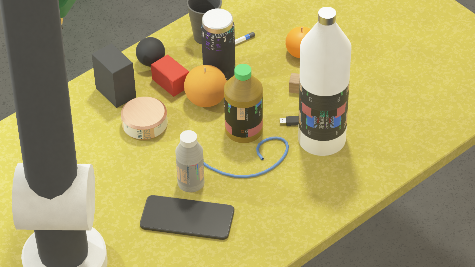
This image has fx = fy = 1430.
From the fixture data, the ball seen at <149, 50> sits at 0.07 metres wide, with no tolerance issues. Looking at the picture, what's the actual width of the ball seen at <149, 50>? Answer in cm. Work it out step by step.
Real span = 7.0 cm, as given
Answer: 7.0 cm
